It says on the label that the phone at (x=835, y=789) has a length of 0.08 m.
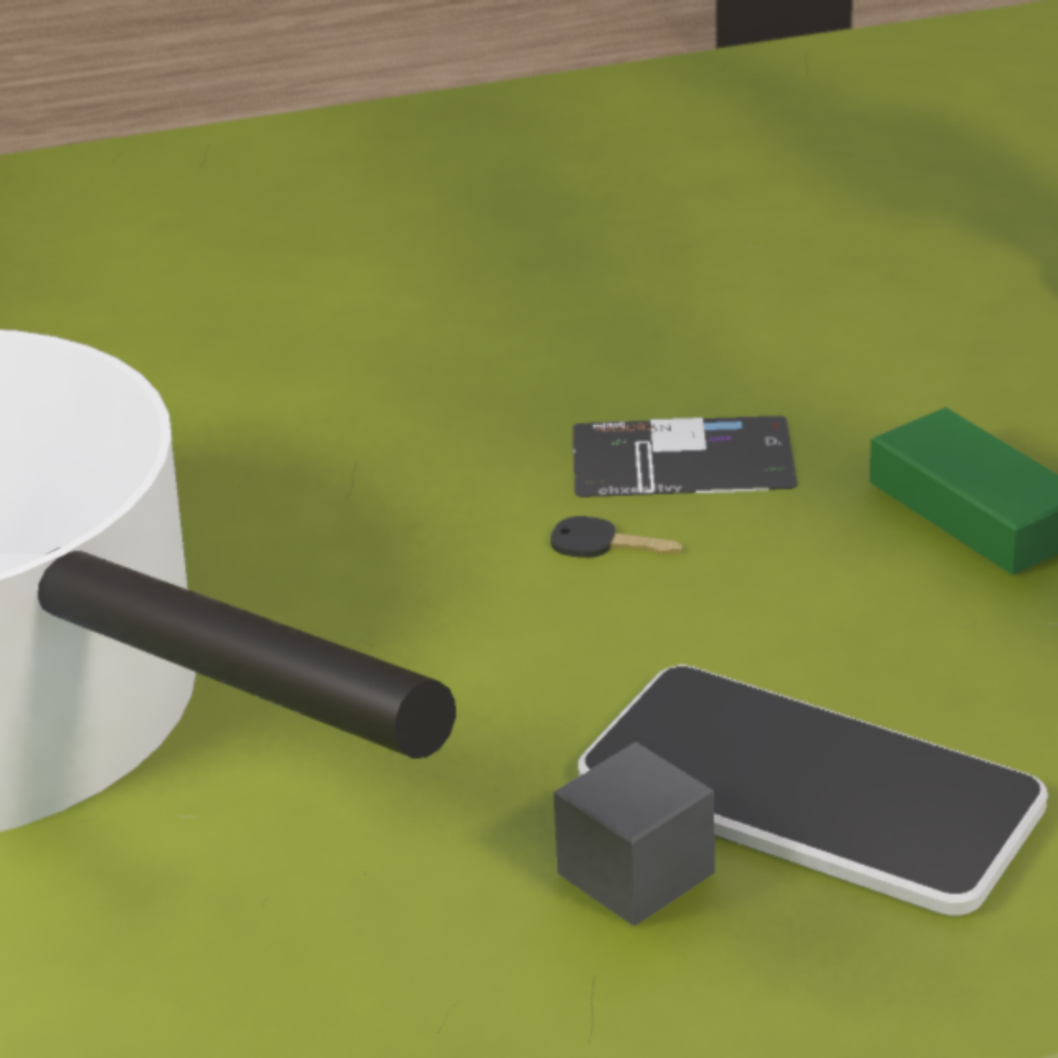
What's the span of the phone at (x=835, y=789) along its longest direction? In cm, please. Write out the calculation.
Real span ~ 8.0 cm (your figure)
Answer: 8.0 cm
